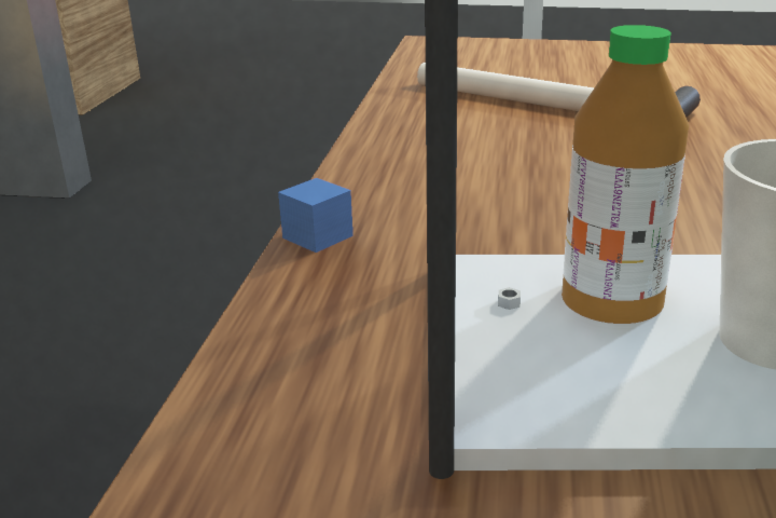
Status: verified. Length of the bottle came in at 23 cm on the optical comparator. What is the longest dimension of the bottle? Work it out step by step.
Physical span = 23.0 cm, as given
No estimate is needed, so the answer is 23.0 cm.
